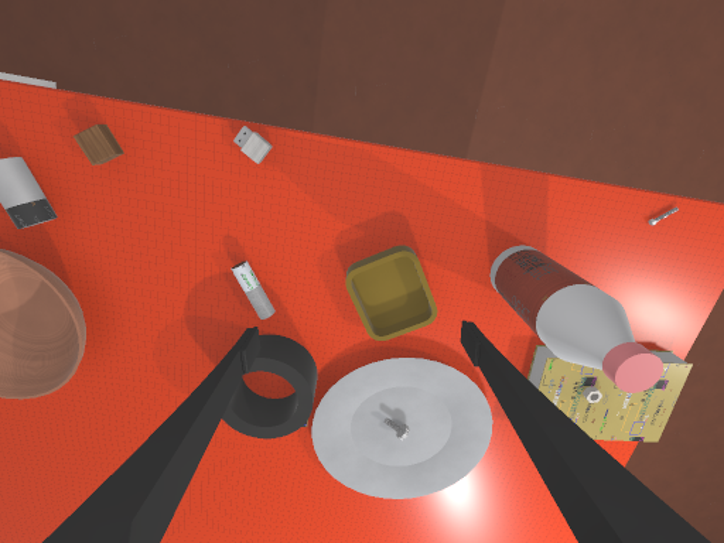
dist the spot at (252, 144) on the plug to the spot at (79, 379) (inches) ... 14.4
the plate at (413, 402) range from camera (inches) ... 18
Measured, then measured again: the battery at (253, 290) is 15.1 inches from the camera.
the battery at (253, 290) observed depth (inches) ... 15.1
